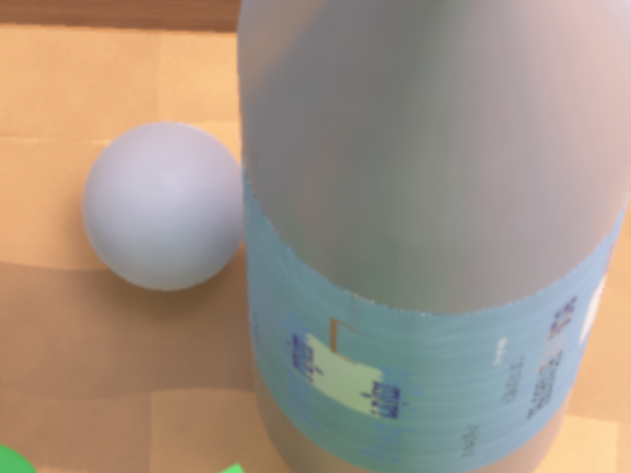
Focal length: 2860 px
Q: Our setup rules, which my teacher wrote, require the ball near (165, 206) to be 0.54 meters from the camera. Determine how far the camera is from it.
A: about 0.655 meters
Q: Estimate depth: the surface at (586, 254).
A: about 0.529 meters
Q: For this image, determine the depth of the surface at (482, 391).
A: about 0.576 meters
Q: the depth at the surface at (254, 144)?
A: about 0.511 meters
